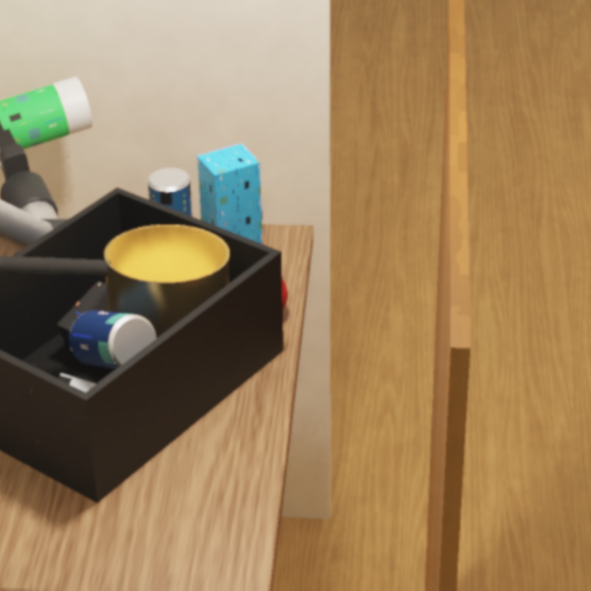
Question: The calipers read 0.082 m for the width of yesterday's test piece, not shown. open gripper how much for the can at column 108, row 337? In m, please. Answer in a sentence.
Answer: The can at column 108, row 337 has a width of 0.07 m.

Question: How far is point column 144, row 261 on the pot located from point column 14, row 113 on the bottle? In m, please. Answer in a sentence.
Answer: The Euclidean distance from point column 144, row 261 on the pot to point column 14, row 113 on the bottle measures 0.46 m.

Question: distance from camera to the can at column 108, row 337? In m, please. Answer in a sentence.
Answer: The can at column 108, row 337 sits 2.17 m from the camera.

